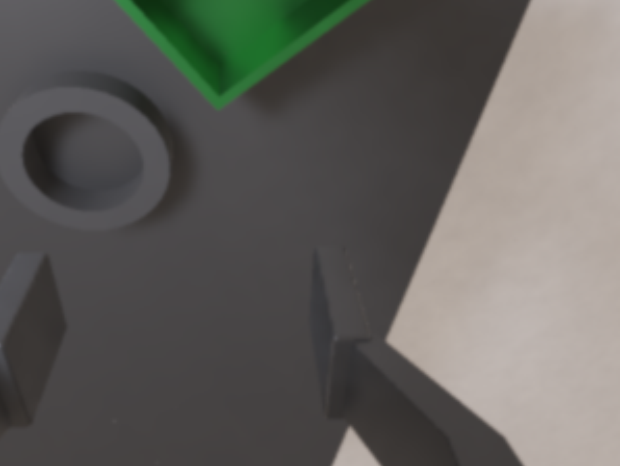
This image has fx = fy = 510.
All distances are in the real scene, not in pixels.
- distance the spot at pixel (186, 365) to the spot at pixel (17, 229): 8 in
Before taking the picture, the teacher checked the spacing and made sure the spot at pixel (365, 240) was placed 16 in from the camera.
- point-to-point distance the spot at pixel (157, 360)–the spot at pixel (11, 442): 7.9 in
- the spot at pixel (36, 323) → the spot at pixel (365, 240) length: 12.5 in
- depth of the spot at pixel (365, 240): 16 in
